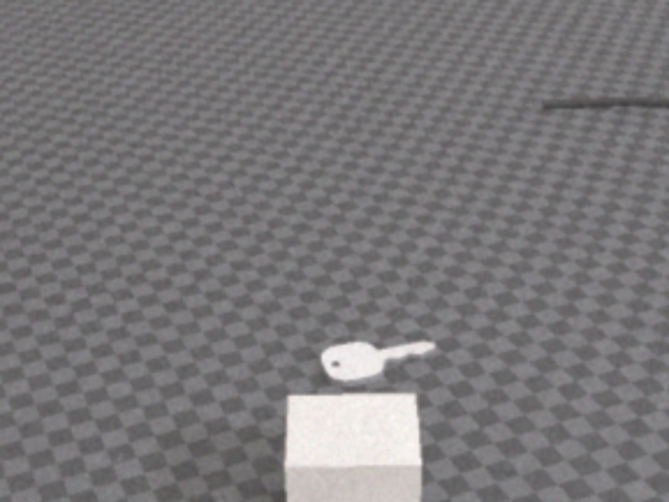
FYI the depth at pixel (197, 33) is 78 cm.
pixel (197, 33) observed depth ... 78 cm
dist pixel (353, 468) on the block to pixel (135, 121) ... 34 cm
